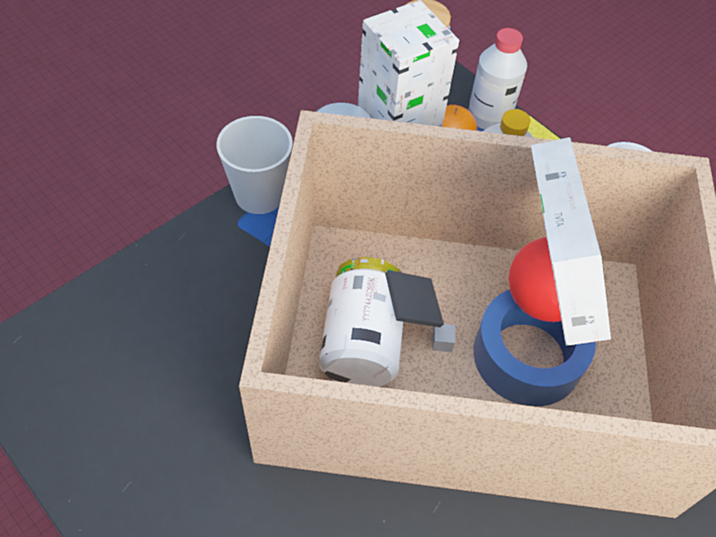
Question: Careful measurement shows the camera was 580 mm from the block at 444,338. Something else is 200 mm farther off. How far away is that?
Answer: 780 mm.

